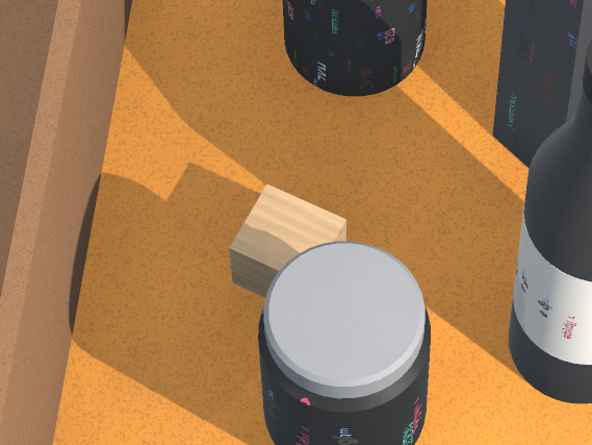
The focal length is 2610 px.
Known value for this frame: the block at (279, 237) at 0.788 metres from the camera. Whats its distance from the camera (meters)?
0.788 metres from the camera.
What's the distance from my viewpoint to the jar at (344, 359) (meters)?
The camera is 0.718 metres from the jar at (344, 359).
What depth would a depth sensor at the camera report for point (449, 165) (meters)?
The depth is 0.825 metres.
